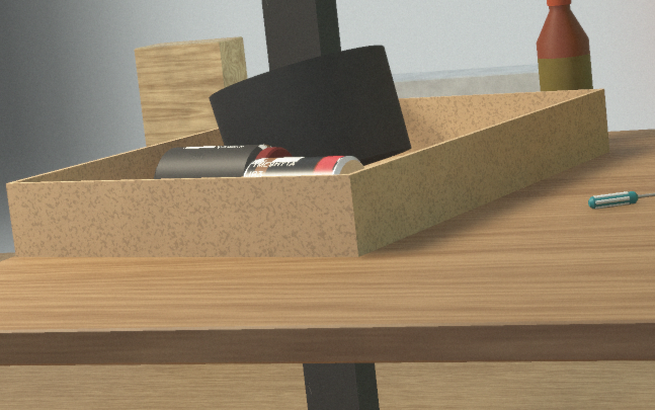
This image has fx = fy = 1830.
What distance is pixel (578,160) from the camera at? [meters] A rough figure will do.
Pixel (578,160) sits about 2.1 m away.
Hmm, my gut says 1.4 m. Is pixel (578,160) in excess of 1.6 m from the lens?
Yep.
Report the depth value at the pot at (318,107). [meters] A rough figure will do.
That's 1.9 m.
